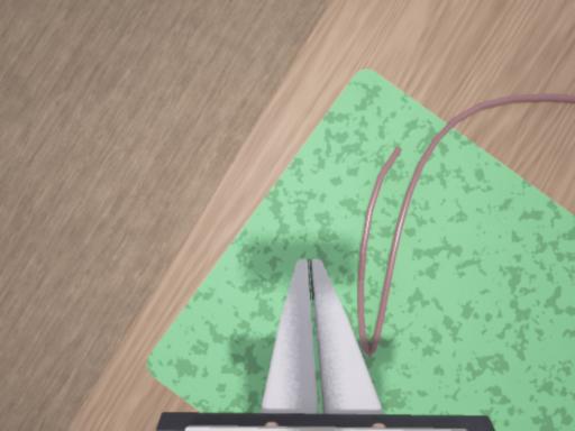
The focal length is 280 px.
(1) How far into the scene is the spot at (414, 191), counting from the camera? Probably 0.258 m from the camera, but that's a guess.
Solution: About 0.228 m
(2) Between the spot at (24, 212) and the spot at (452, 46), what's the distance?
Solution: About 1.335 m
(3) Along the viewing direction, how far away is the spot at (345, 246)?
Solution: About 0.227 m
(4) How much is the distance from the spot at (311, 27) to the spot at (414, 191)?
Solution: About 1.041 m
